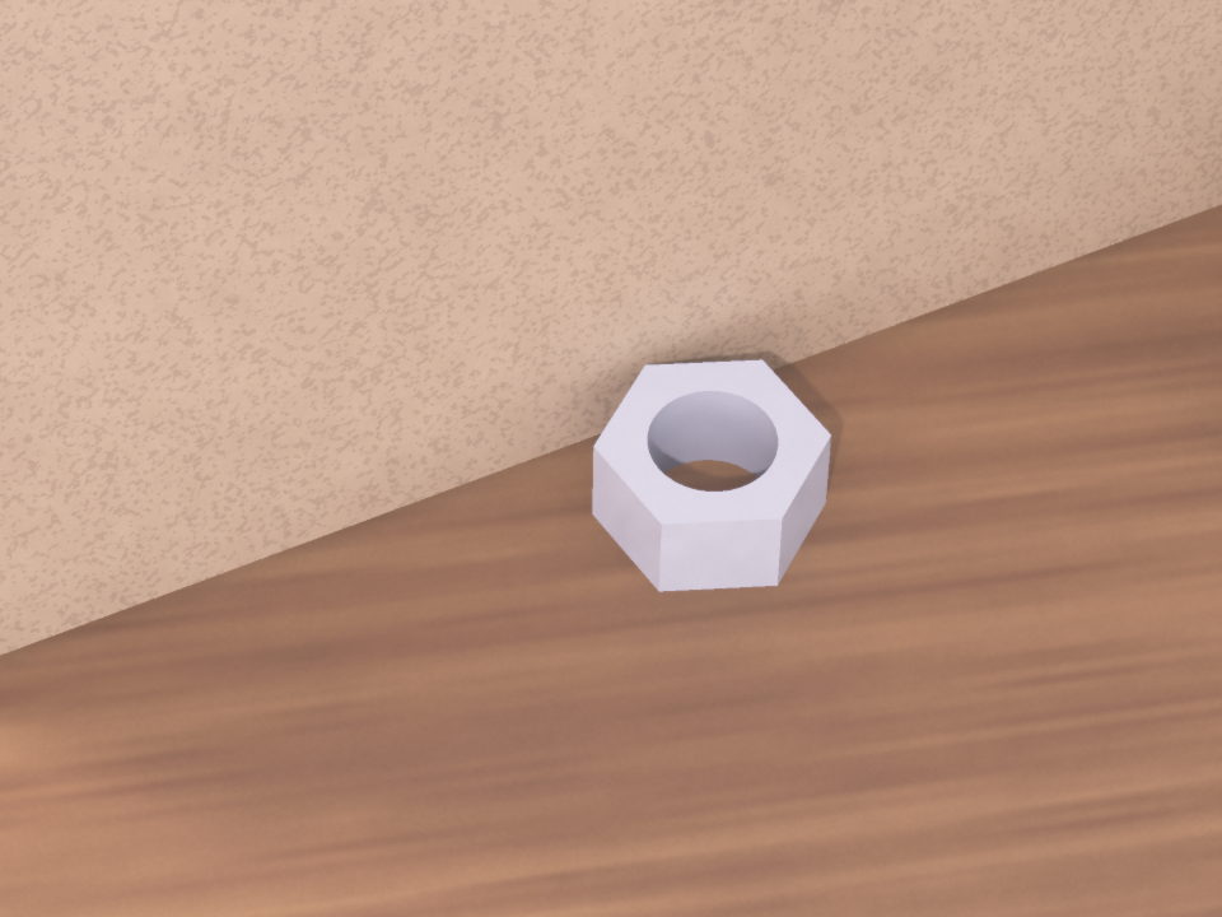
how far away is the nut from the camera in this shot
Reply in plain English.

The depth is 0.704 metres.

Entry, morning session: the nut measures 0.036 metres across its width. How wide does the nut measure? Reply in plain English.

0.036 metres wide.

